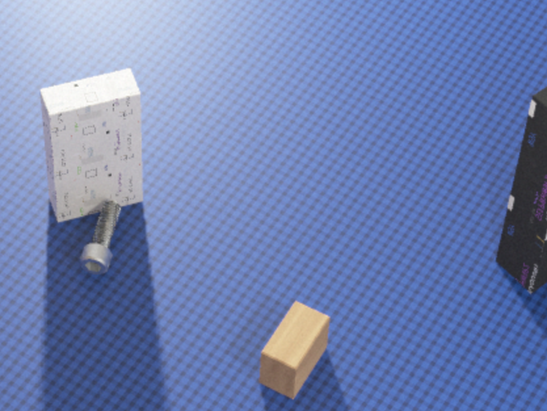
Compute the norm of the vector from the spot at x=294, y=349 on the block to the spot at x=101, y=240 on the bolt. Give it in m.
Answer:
I'd say 0.26 m.
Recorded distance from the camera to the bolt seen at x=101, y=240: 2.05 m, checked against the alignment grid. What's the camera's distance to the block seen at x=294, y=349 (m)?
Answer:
1.93 m from the camera.
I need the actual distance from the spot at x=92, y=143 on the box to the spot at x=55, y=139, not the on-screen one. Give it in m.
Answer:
It comes to 0.04 m.
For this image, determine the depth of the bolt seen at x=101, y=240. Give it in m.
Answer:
The camera is 2.05 m from the bolt seen at x=101, y=240.
